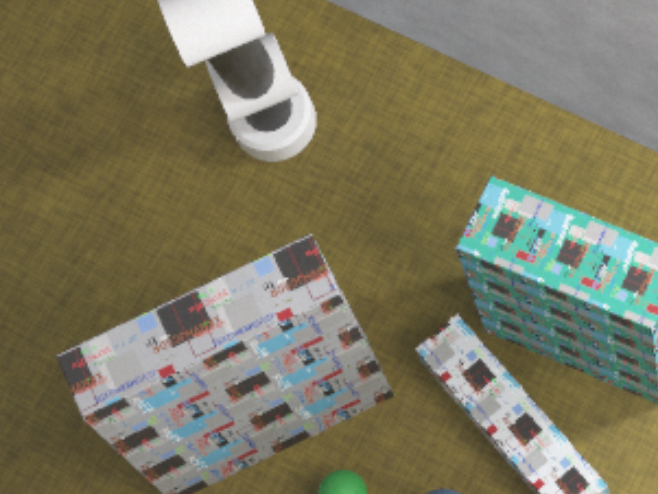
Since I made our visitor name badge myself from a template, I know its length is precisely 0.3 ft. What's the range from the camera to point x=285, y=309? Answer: approximately 5.6 ft
